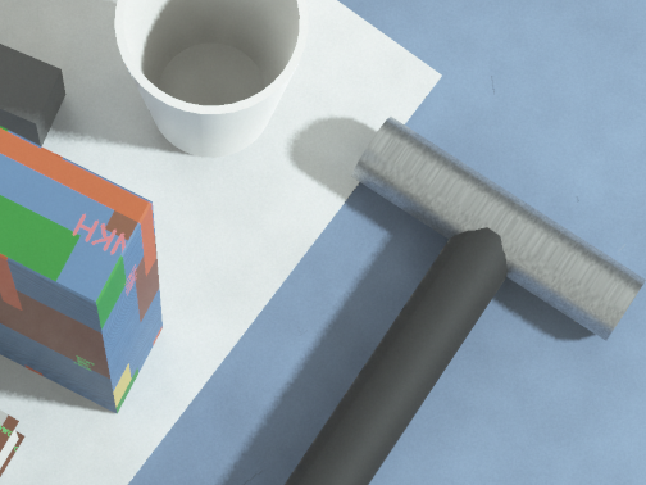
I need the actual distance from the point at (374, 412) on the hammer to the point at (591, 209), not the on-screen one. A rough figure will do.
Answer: 0.12 metres
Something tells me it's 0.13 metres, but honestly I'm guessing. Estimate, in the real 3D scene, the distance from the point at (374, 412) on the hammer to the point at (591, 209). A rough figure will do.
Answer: 0.12 metres
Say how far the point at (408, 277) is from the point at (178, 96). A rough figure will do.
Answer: 0.11 metres
